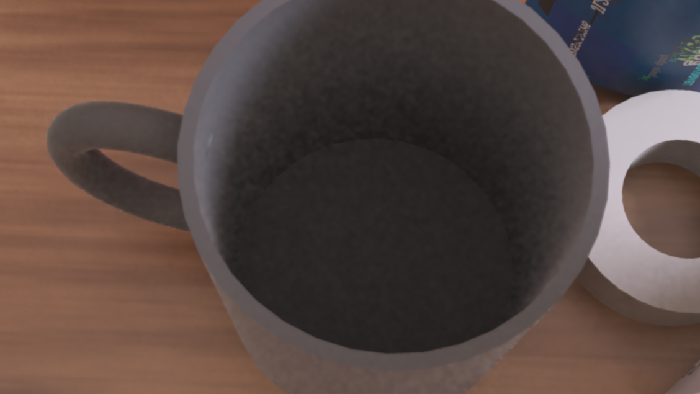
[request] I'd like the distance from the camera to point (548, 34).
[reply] 0.22 metres
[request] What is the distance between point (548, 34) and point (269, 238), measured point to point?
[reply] 0.11 metres
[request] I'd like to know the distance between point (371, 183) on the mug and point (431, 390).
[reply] 0.08 metres
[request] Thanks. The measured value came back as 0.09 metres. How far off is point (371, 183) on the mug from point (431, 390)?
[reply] 0.09 metres
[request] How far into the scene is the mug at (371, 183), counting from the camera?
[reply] 0.33 metres
